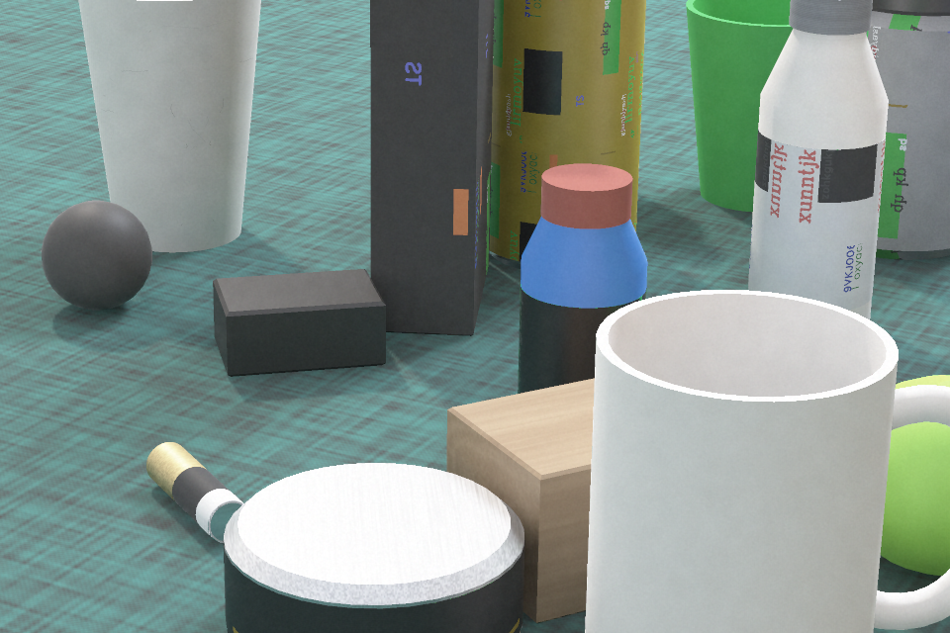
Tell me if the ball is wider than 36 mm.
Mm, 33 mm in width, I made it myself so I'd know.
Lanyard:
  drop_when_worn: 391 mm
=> No.
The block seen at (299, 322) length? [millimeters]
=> It's 51 mm long.
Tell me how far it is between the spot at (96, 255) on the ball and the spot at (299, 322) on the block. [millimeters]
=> I get 73 mm.
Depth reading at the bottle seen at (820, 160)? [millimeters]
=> The camera is 651 mm from the bottle seen at (820, 160).
